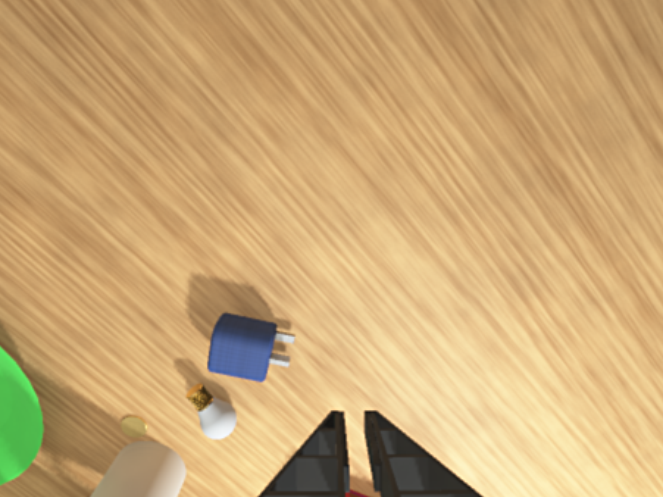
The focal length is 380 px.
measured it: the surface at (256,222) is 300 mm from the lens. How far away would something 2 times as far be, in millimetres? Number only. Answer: 600
